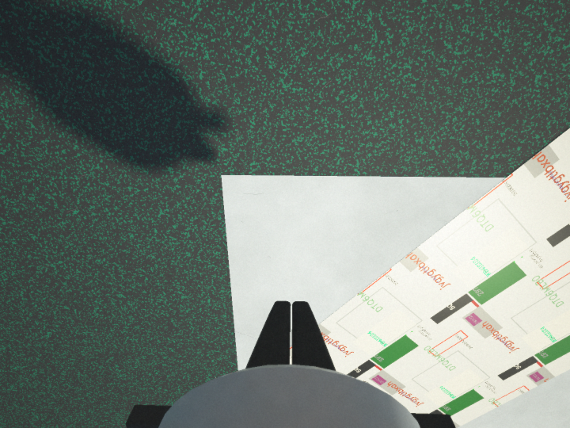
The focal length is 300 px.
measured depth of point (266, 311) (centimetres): 25.6
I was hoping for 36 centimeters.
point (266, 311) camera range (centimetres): 25.6
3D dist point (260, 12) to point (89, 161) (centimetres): 14.6
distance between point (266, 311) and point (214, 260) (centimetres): 6.4
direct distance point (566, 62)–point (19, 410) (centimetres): 55.4
